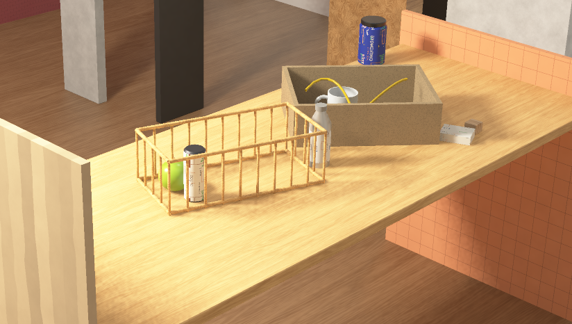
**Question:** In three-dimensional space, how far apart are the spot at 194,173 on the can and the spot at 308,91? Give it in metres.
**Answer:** 0.7 meters

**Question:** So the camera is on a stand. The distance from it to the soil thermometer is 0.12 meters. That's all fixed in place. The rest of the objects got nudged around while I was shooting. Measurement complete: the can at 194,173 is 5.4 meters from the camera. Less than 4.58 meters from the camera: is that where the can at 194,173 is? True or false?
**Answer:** false

